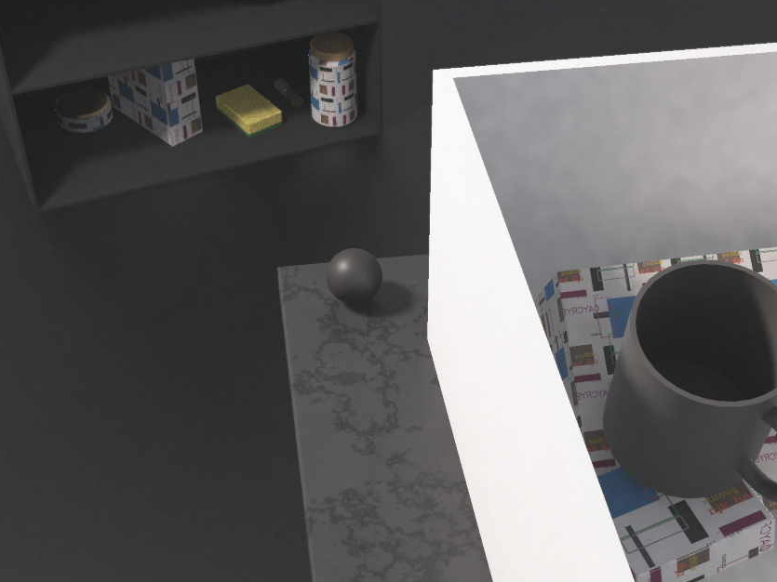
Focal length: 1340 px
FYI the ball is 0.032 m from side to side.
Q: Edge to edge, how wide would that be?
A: That's given as 0.032 m.
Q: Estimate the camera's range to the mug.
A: The camera is 0.621 m from the mug.
